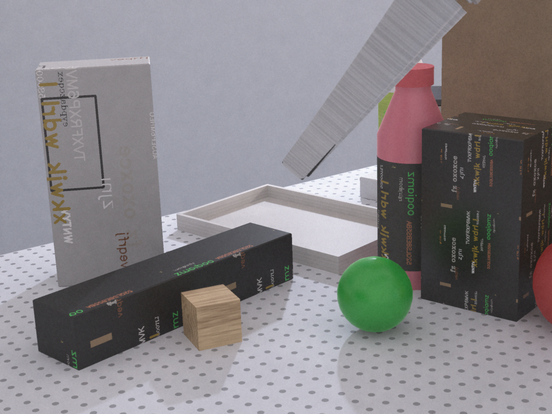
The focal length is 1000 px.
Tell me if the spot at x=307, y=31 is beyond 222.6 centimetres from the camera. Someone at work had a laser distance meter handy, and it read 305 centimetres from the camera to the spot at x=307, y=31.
Yes
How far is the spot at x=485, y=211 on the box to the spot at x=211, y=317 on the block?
Straight line: 19.5 centimetres.
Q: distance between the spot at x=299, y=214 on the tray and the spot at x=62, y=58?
It comes to 227.4 centimetres.
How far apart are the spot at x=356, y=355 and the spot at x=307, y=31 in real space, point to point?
249.8 centimetres
